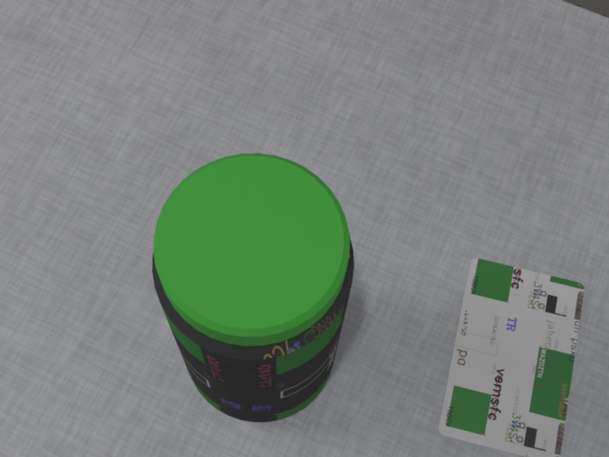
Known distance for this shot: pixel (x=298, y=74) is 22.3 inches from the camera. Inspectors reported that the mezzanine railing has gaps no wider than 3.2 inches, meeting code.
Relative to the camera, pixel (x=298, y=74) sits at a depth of 22.3 inches.
